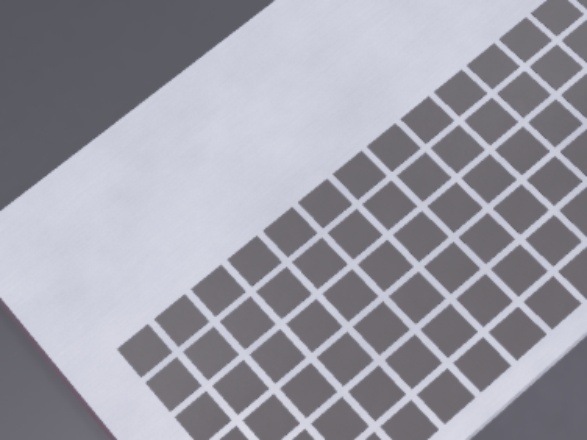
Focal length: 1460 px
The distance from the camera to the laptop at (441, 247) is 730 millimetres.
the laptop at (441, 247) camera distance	730 millimetres
